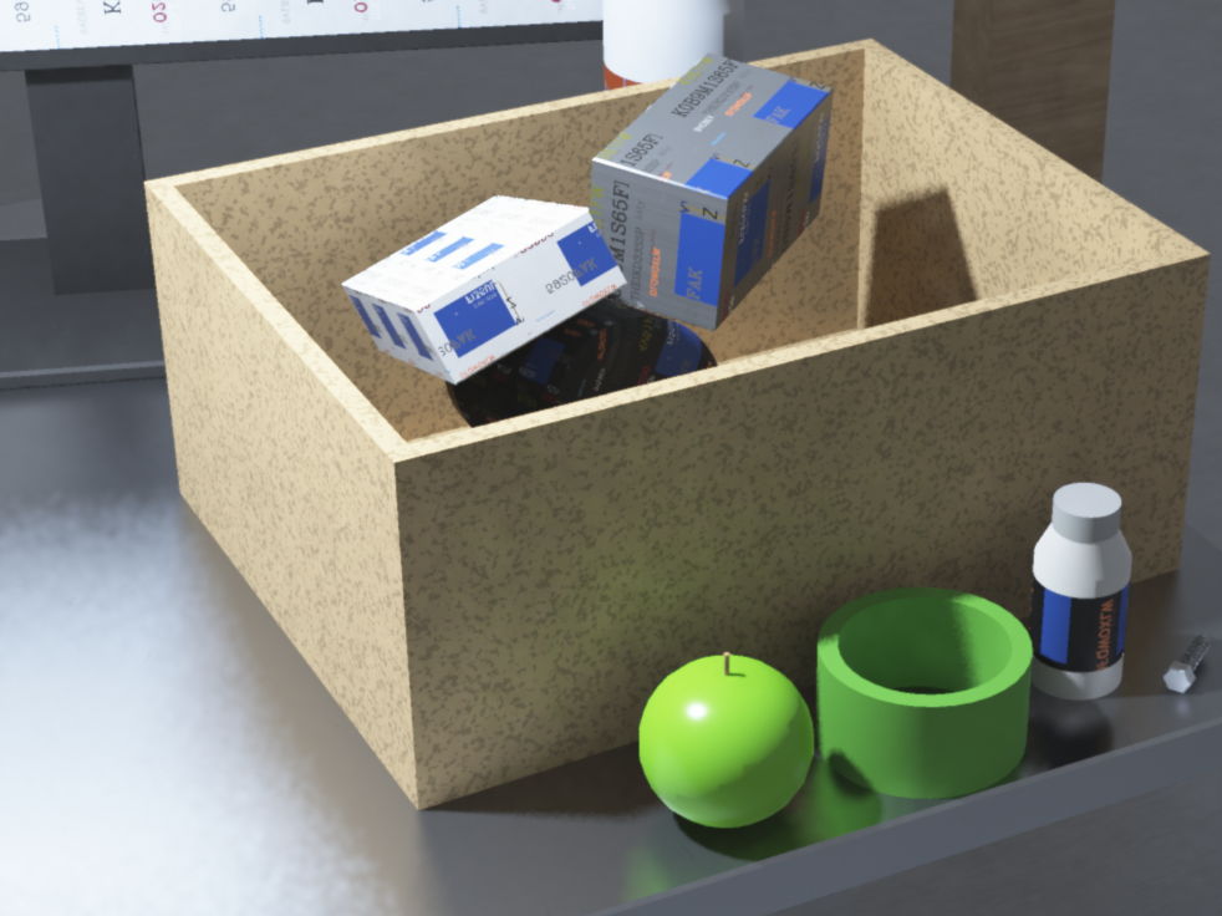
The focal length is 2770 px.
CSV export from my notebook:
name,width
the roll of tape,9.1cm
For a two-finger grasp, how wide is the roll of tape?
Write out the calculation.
Actual span ≈ 9.1 cm (given)
No estimate is needed, so the answer is 9.1 cm.
